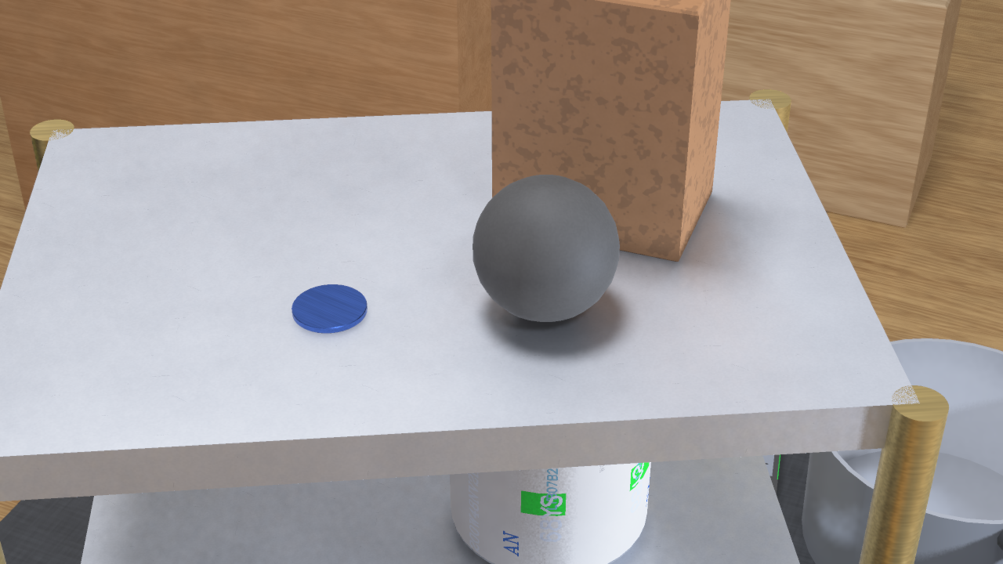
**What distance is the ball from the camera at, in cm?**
~40.9 centimeters

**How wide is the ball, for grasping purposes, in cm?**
~4.2 centimeters

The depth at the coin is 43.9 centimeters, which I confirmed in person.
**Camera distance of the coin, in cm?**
43.9 centimeters

